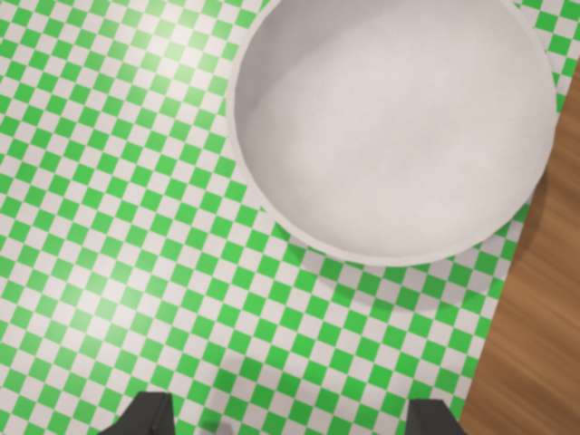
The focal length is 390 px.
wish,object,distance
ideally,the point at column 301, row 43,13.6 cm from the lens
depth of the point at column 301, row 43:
16.3 cm
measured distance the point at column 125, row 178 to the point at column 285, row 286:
8.5 cm
